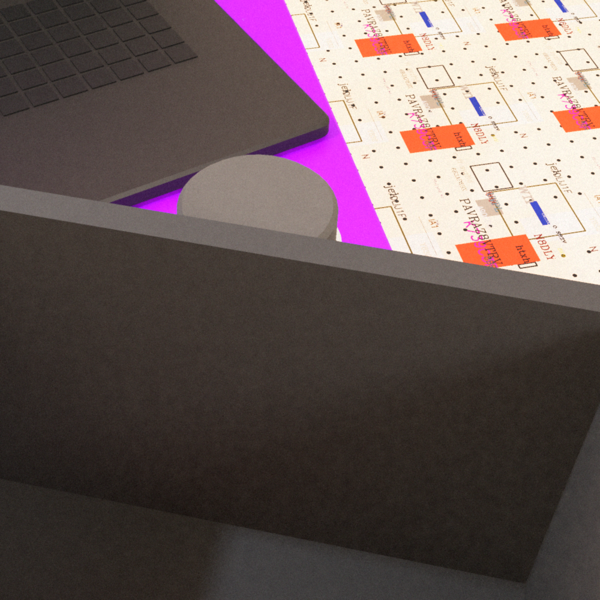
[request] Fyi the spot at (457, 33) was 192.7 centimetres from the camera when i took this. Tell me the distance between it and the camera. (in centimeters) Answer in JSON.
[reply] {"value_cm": 192.7}
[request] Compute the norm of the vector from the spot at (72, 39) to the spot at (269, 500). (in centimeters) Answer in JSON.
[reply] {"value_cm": 39.9}
